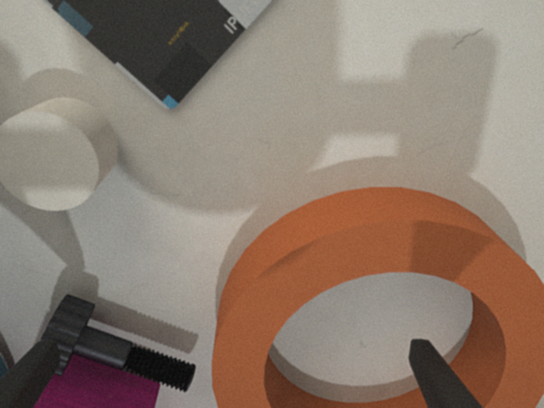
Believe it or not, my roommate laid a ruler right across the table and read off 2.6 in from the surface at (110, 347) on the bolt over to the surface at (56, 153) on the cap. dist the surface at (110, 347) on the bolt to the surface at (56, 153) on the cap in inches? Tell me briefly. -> The stated value is 2.6 in.
